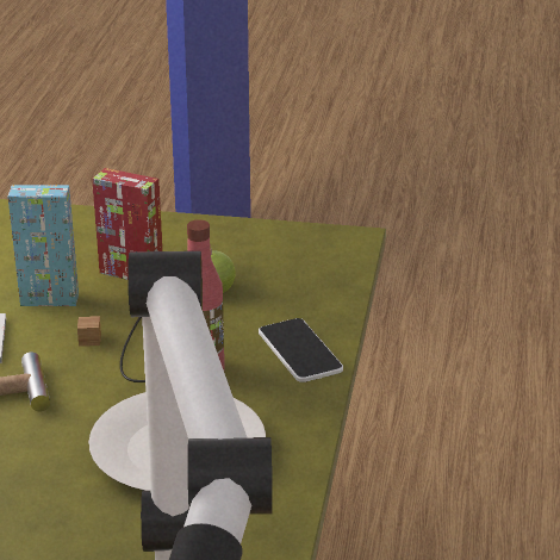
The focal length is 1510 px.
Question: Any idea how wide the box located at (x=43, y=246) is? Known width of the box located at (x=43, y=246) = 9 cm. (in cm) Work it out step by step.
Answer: Actual size = 9.0 cm (your figure)
So the width is 9.0 cm.
